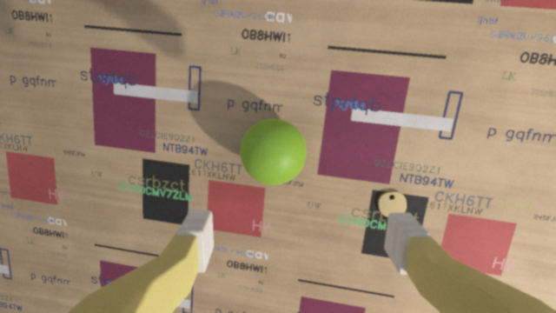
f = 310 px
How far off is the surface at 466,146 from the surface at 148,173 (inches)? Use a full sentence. The 3D distance between the surface at 148,173 and the surface at 466,146 comes to 9 inches.
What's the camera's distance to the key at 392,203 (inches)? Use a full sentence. The z-distance from the camera to the key at 392,203 is 8.5 inches.
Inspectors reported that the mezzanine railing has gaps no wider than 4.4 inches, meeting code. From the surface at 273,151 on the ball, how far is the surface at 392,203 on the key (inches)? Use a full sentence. Taking depth into account, the surface at 273,151 on the ball and the surface at 392,203 on the key are 3.8 inches apart.
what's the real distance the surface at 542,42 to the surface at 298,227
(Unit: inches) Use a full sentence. From the surface at 542,42 to the surface at 298,227 it is 7.6 inches.
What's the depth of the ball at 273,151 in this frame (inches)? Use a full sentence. The distance from the camera to the ball at 273,151 is 7 inches.
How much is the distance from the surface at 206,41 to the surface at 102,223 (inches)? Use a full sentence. The straight-line distance between the surface at 206,41 and the surface at 102,223 is 6.8 inches.
